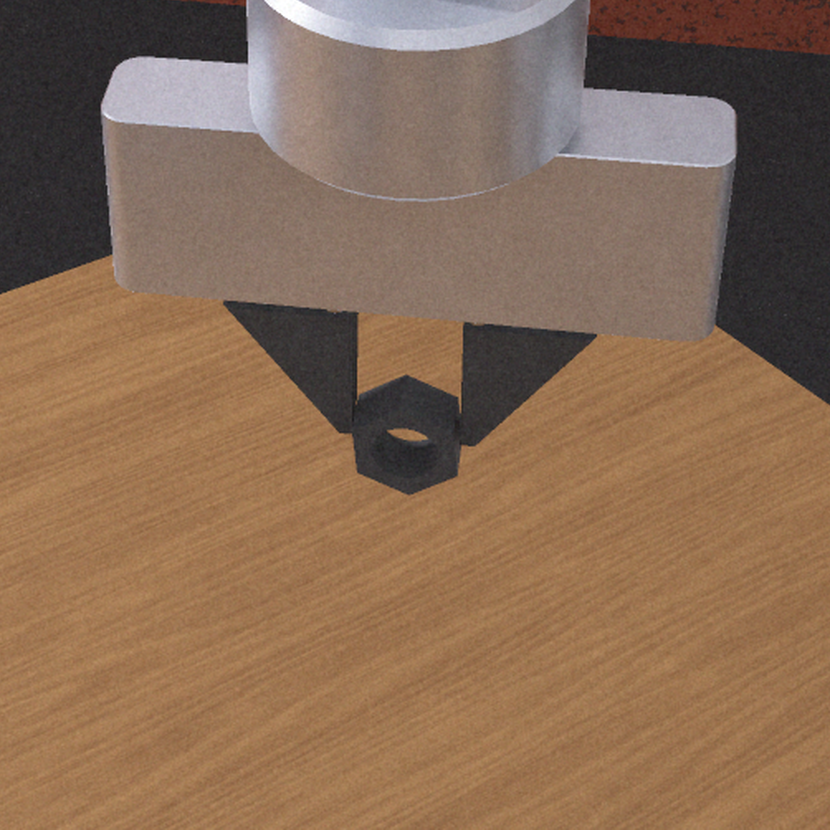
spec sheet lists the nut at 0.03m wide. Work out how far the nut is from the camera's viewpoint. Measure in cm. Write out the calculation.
Real size = 3.0 cm, as given
Edges: (352, 435), (458, 435)
Apparent size = 458 - 352 = 106 px
Focal length: about 2300 px
Distance from the camera = focal length * real size / apparent size = 2300 * 3.0 / 106 = 65.1 cm
